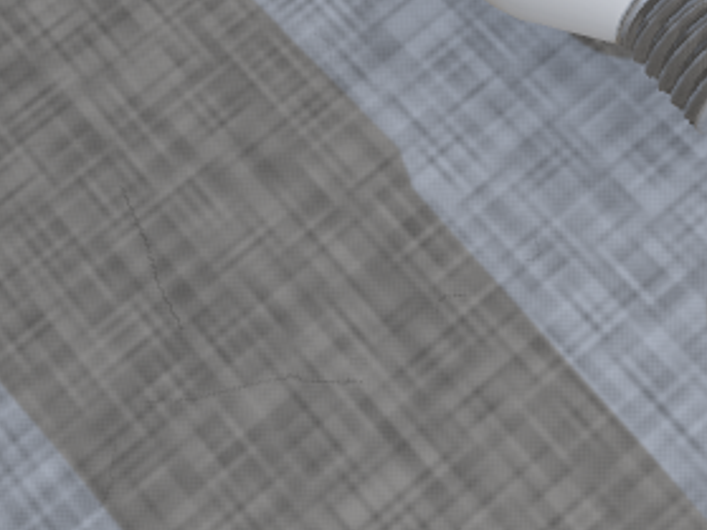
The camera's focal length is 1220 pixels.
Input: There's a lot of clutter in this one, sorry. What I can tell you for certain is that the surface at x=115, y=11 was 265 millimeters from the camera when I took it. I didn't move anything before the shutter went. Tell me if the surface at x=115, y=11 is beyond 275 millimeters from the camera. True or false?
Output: false
